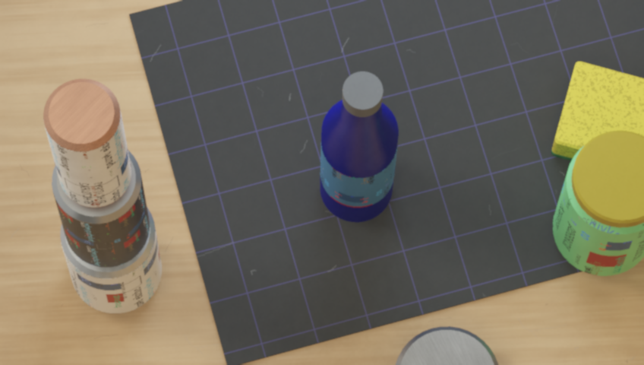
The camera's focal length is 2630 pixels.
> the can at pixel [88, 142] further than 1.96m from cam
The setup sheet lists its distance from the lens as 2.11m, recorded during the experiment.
yes
